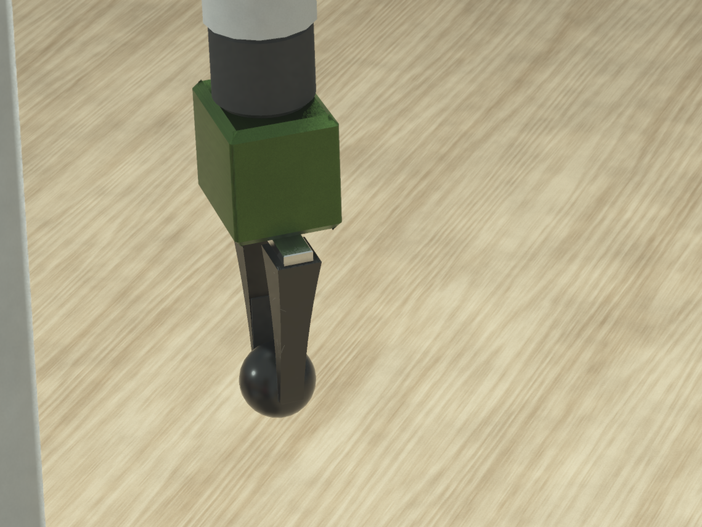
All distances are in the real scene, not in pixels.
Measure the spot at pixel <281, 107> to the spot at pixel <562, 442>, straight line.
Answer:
0.43m
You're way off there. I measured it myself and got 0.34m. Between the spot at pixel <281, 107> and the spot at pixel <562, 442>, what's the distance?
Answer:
0.34m
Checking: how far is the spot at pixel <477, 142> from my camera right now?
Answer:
1.57m
